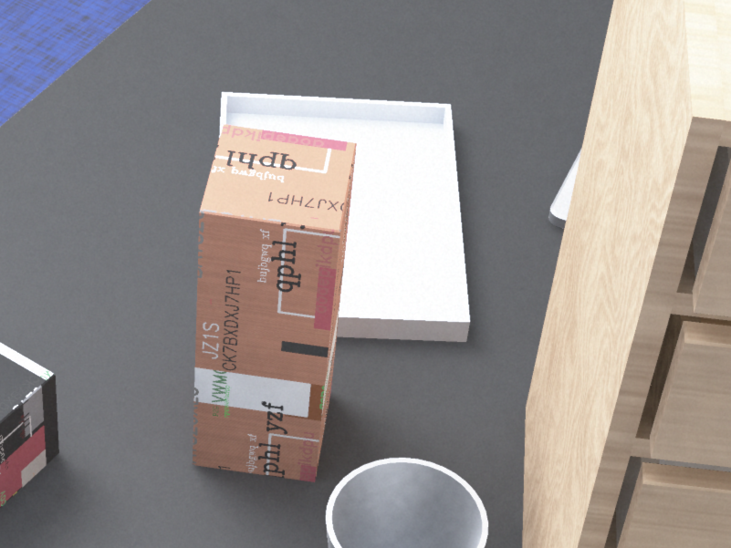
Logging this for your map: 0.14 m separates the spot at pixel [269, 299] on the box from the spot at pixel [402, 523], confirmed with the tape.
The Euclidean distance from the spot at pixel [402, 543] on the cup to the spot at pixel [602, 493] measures 0.23 m.
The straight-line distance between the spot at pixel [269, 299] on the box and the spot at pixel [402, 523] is 0.14 m.
